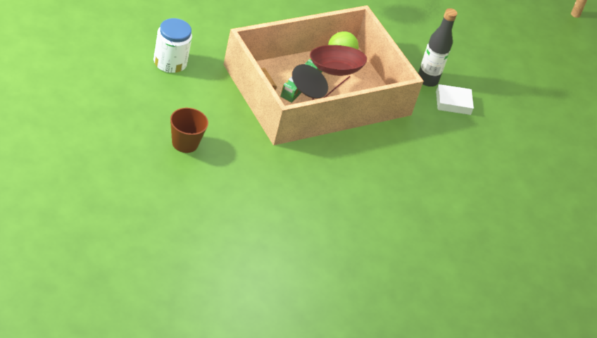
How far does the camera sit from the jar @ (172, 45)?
11 feet.

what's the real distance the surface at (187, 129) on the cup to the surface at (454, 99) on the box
2.4 feet.

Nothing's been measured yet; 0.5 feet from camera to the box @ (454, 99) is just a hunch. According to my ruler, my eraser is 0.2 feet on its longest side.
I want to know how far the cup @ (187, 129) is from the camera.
10.8 feet.

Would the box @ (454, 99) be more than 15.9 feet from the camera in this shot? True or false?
False.

